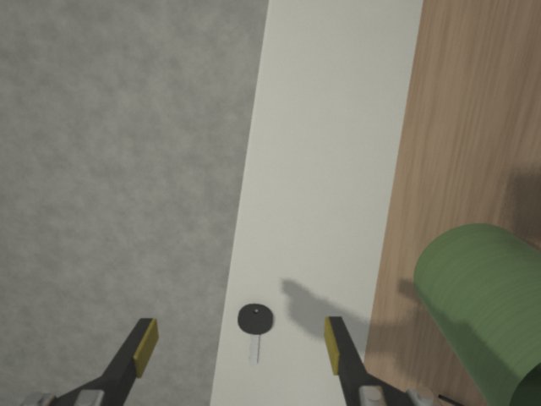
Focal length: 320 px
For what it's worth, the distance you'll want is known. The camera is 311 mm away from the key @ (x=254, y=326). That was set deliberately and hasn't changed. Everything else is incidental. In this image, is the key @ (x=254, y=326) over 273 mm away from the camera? yes
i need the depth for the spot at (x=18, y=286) approximately 1594 mm
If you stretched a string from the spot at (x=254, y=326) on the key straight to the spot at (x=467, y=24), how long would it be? approximately 297 mm
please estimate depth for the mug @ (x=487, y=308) approximately 199 mm
